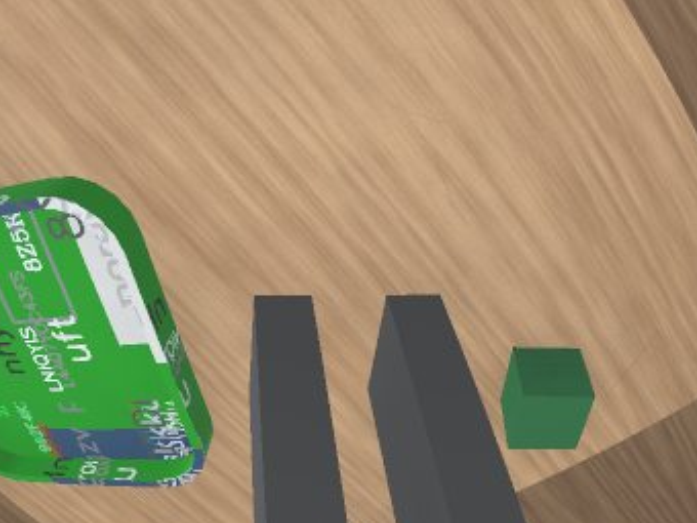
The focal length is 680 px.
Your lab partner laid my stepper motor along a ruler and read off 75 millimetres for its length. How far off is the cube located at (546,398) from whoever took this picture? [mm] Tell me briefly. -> 172 millimetres.
